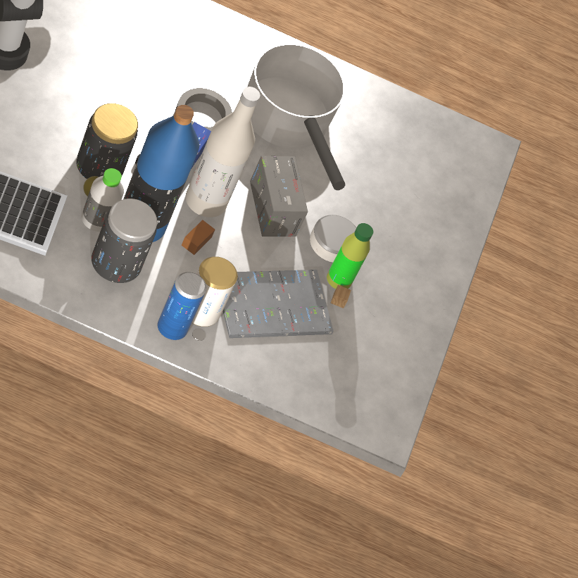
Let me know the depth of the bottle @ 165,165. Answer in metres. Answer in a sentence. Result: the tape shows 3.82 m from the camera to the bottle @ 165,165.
The camera is 3.82 m from the bottle @ 165,165.

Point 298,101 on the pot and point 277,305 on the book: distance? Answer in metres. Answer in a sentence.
I get 0.47 m.

